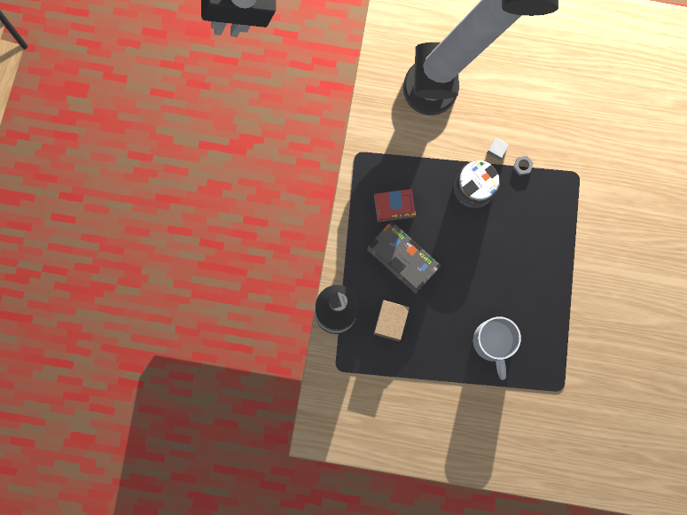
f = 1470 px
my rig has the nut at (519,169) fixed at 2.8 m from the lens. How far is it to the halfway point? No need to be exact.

1.4 m.

